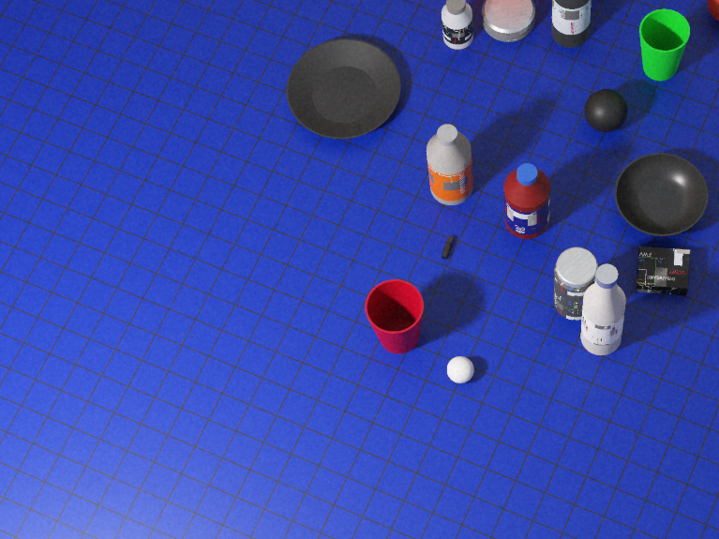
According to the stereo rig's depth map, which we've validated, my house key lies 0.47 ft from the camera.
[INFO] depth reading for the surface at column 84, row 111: 9.7 ft
